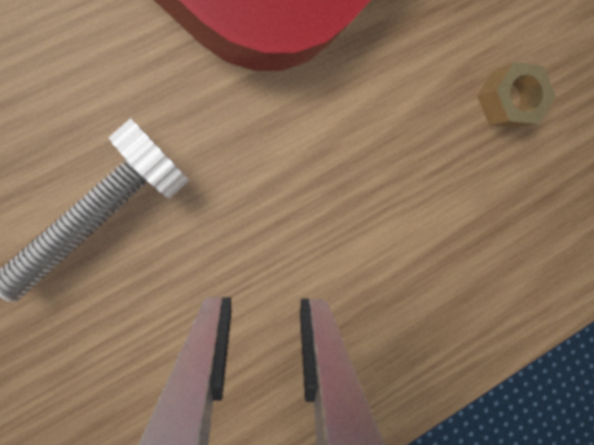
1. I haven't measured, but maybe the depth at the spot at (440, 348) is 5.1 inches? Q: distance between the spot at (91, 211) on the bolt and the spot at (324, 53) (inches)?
5.6 inches
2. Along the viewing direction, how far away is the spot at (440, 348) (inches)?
10.1 inches
